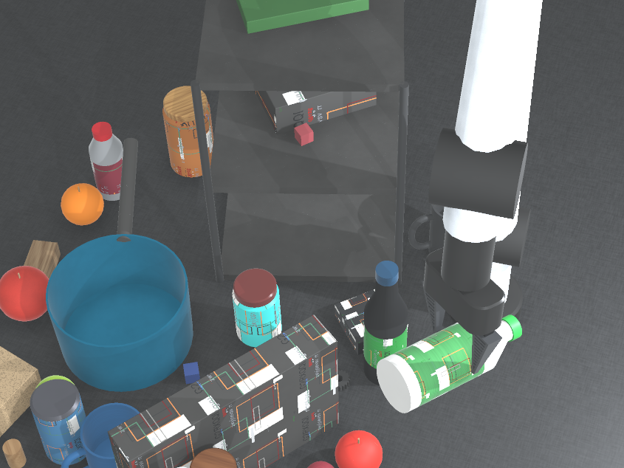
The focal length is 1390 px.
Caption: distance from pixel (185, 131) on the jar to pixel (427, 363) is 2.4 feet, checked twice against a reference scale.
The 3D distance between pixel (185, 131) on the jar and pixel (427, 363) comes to 2.4 feet.
